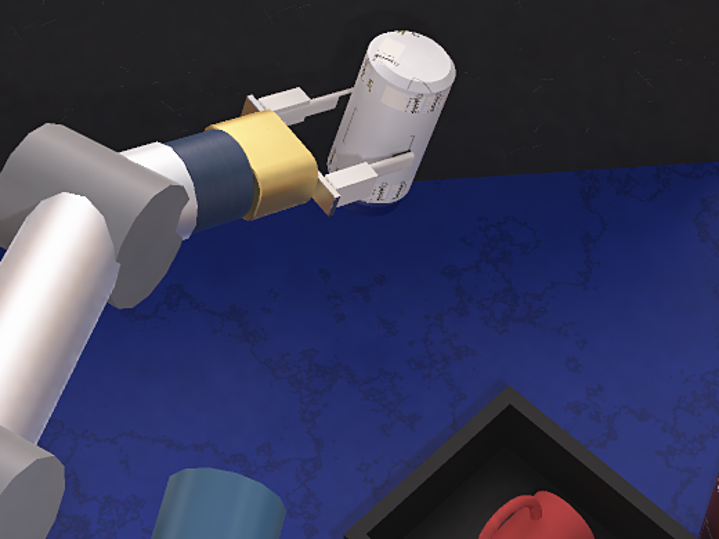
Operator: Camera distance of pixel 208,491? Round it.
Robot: 45 inches.
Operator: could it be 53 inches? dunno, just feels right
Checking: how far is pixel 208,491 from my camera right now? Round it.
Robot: 45 inches.
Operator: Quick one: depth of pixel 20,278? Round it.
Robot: 53 inches.
